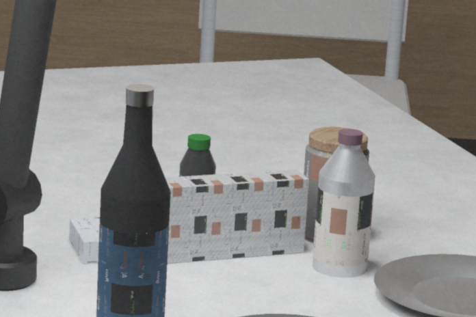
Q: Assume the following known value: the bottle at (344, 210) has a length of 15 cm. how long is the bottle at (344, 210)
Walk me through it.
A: Real size = 15.0 cm (your figure)
So the length is 15.0 cm.
